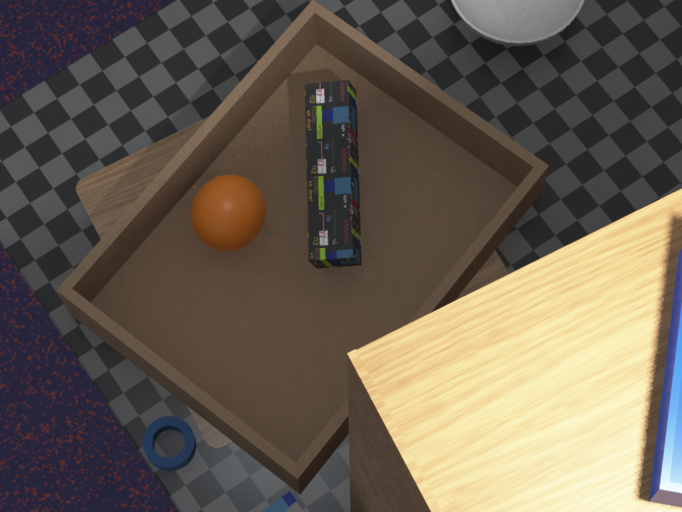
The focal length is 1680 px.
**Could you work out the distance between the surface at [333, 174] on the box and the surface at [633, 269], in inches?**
About 25.4 in.

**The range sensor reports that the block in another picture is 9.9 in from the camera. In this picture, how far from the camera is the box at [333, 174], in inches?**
I'd say 66.1 in.

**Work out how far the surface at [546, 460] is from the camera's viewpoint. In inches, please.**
Approximately 40.5 in.

